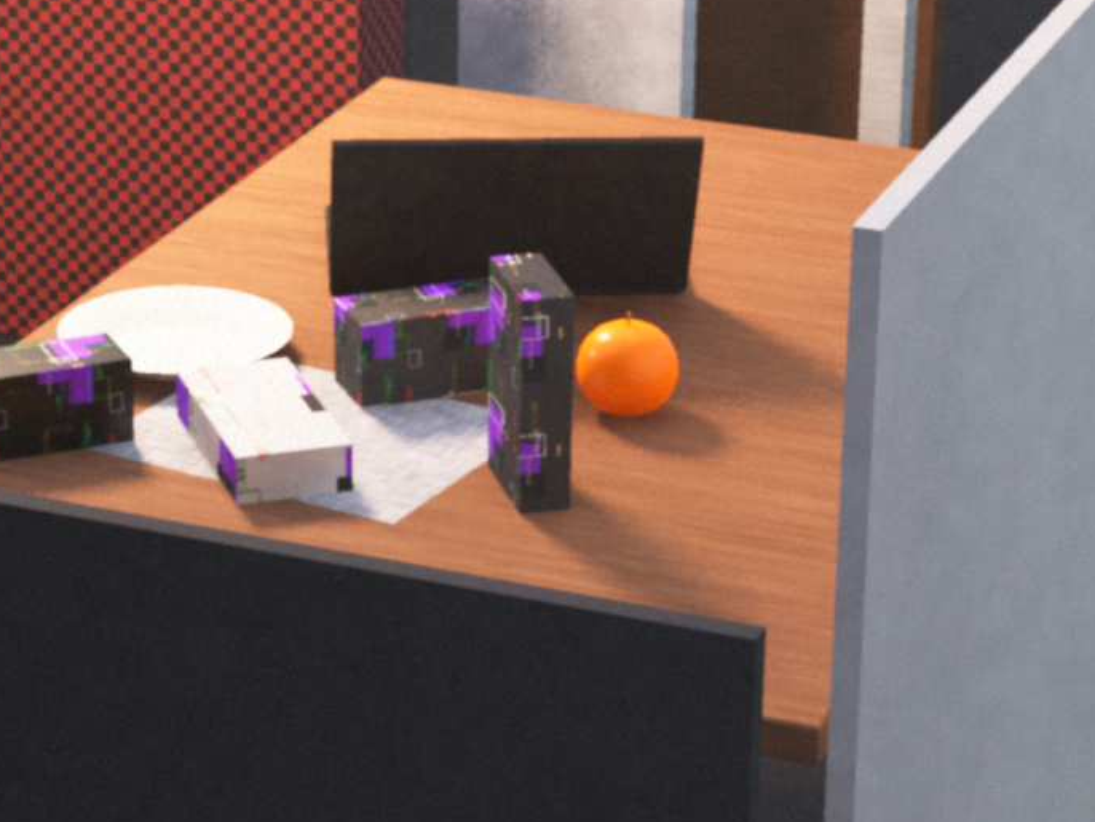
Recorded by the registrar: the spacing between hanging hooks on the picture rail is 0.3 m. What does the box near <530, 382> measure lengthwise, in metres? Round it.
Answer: 0.2 m
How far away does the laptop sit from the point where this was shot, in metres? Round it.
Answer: 3.4 m
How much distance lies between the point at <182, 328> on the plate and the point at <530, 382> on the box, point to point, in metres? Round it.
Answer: 0.5 m
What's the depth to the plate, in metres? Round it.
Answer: 3.4 m
